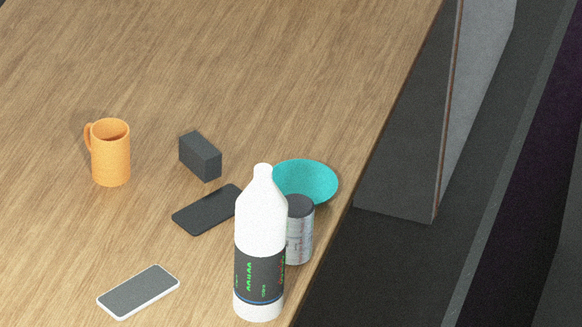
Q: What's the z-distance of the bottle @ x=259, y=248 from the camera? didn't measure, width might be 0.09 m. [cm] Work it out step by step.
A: Real size ≈ 8.6 cm
Edge pixels: (234, 241), (285, 243)
Apparent size = sqrt((285 - 234)^2 + (243 - 241)^2) = 51 px
Focal length ≈ 1820 px
Depth = focal length * real size / apparent size = 1820 * 8.6 / 51 = 306.9 cm
